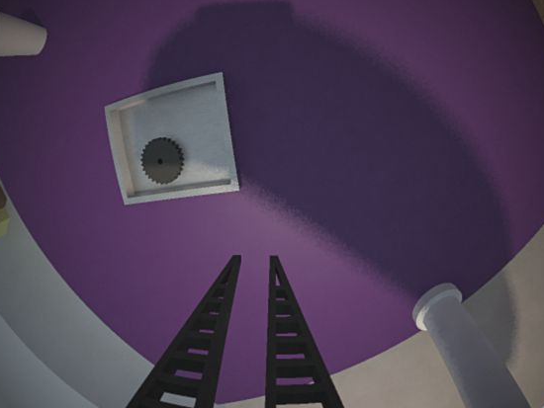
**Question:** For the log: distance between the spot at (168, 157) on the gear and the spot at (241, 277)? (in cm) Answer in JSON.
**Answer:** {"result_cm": 17.1}

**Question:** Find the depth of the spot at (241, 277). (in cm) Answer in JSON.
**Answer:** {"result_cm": 29.9}

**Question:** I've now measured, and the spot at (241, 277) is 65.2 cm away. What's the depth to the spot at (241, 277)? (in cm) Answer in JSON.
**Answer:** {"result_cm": 65.2}

